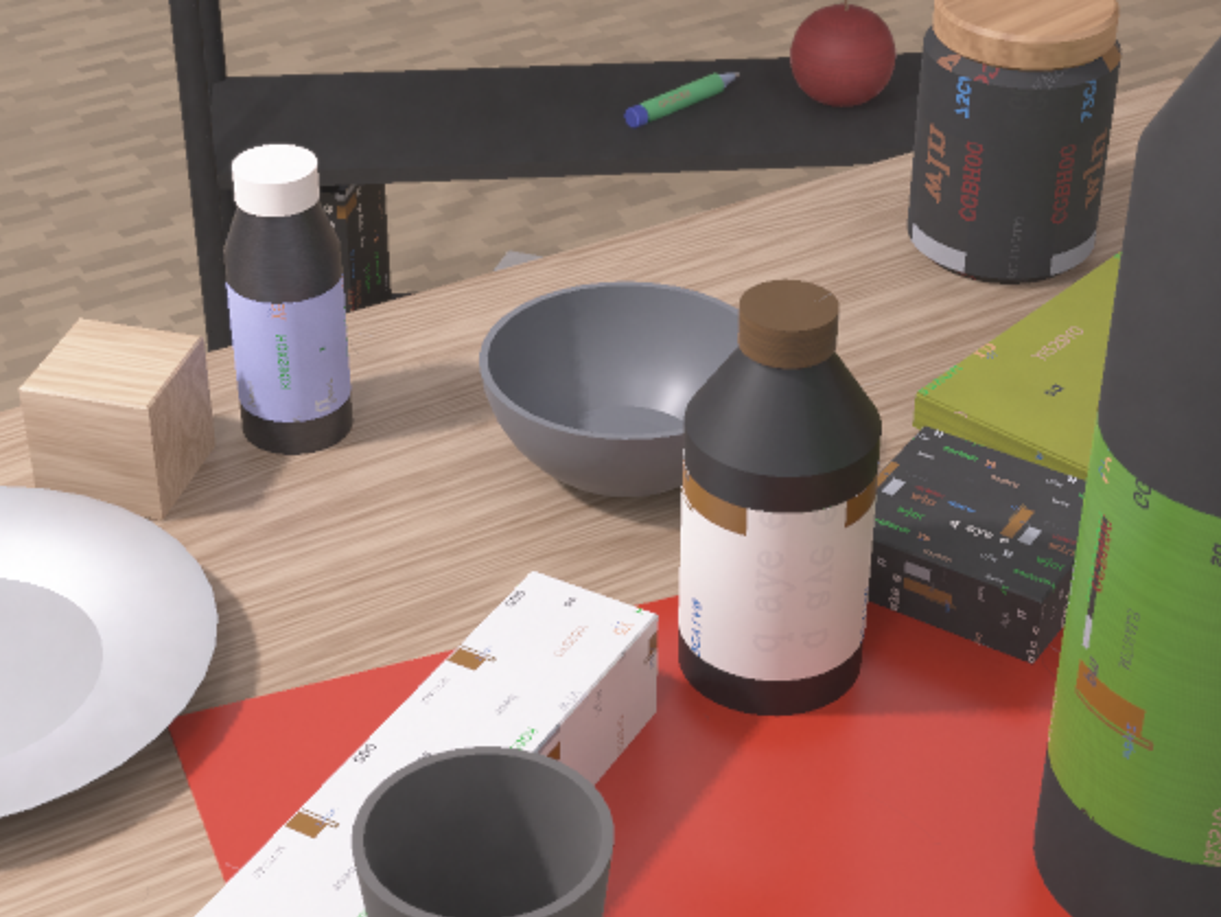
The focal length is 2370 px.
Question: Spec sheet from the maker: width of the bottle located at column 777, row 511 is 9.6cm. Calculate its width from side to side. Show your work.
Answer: True size = 9.6 cm (from the question)
No estimate is needed, so the answer is 9.6 cm.
